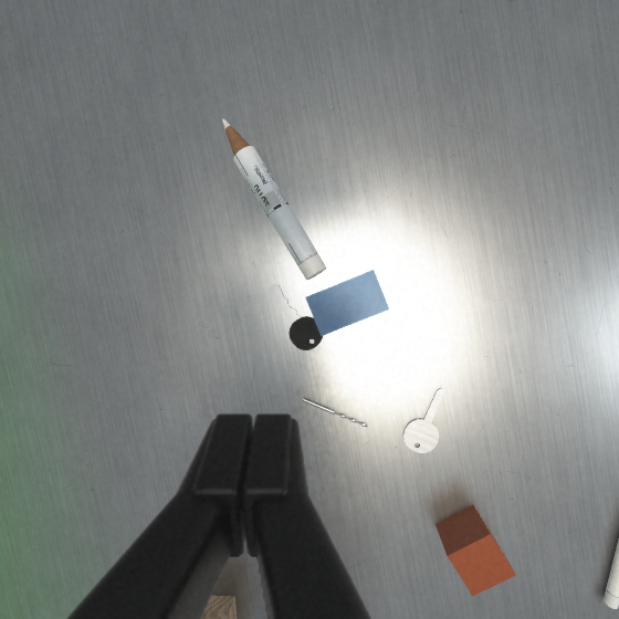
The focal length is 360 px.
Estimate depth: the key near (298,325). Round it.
27 cm
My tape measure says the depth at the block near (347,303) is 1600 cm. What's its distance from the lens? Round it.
I think there's been a mix-up: it looks like 23 cm, not 1600 cm.
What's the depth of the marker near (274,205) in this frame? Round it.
25 cm
